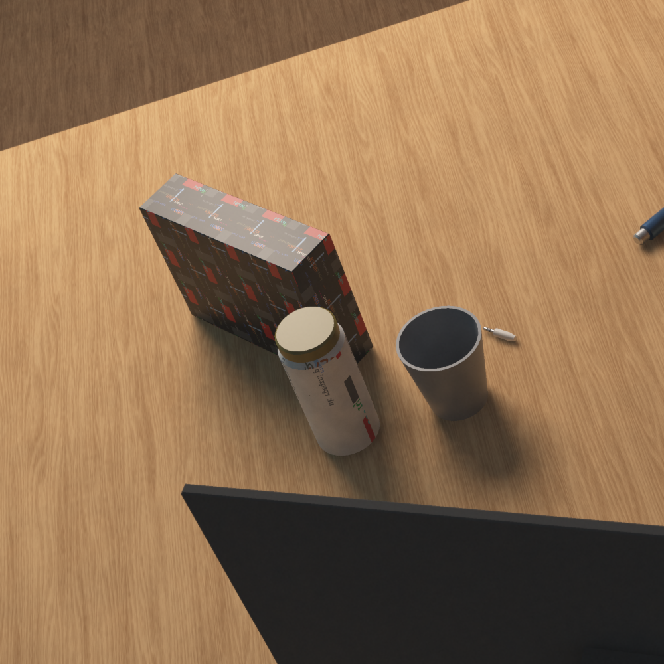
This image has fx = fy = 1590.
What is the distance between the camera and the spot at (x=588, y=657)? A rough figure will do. 98 centimeters
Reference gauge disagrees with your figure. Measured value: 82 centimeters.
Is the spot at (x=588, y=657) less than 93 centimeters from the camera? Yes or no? yes
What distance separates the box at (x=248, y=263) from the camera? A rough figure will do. 128 centimeters
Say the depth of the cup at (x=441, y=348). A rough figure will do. 128 centimeters
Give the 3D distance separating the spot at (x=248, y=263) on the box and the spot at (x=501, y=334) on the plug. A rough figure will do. 22 centimeters
